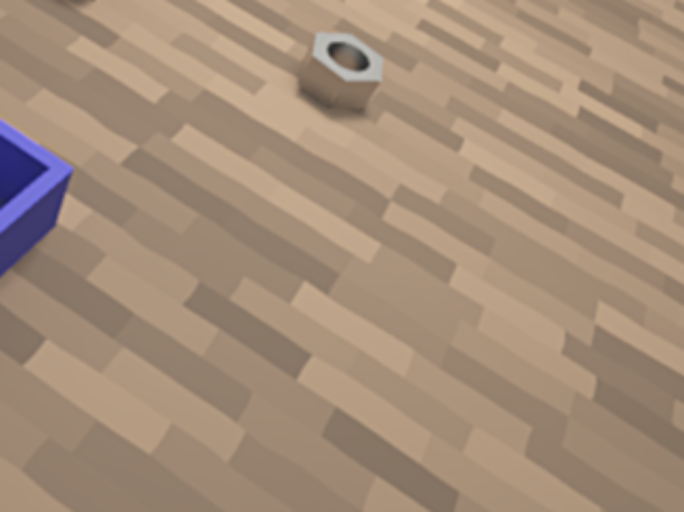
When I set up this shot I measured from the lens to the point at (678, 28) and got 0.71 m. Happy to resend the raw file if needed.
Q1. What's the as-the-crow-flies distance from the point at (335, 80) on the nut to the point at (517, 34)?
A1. About 0.196 m.

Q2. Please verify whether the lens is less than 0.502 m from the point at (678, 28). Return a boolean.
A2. False

